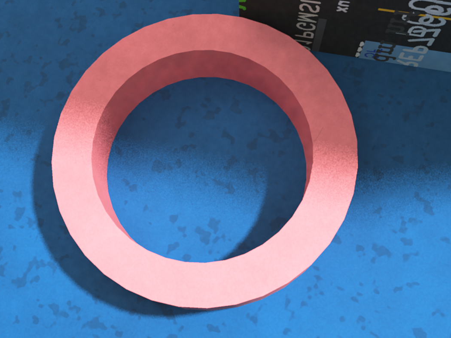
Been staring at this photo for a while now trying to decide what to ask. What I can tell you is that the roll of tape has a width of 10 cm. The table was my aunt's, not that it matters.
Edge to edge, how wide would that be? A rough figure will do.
10 cm
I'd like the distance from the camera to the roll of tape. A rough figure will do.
Approx. 21 cm
